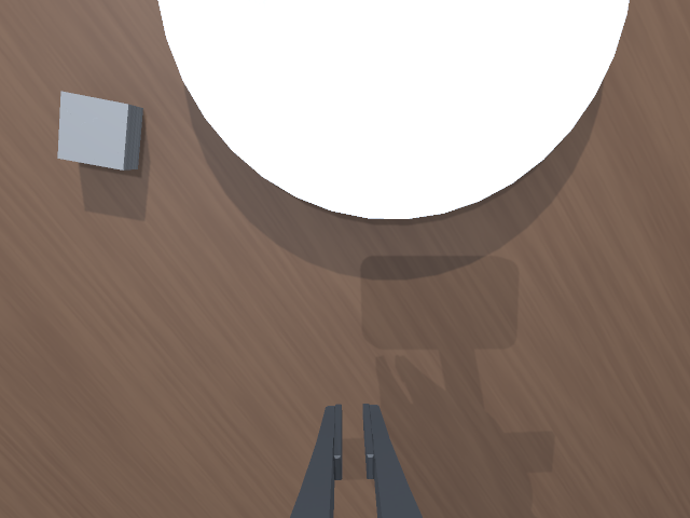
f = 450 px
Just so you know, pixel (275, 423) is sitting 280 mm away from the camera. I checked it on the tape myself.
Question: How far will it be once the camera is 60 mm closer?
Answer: 220 mm

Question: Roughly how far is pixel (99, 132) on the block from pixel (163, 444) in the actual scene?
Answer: approximately 186 mm

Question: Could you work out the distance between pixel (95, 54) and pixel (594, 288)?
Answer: approximately 303 mm

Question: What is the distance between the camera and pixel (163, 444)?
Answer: approximately 280 mm

